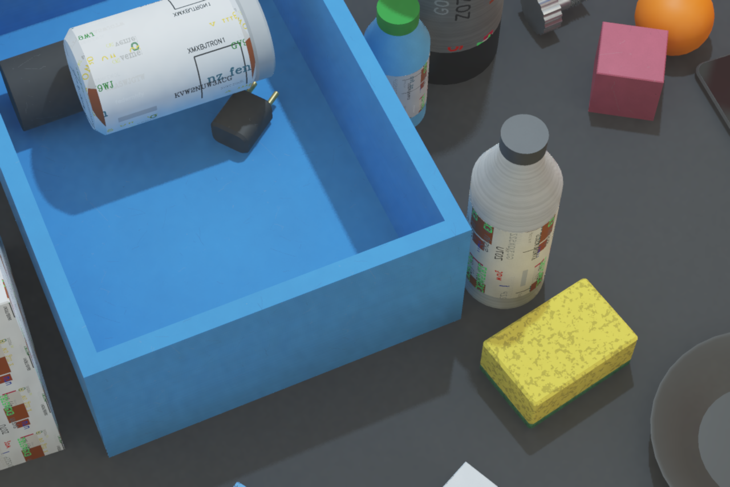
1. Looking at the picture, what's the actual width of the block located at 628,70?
The block located at 628,70: about 2 inches.
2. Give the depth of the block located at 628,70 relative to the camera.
Roughly 46.7 inches from the viewpoint.
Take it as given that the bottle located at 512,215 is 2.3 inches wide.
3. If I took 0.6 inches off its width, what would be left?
Going by the figure you gave, it's 1.7 inches.
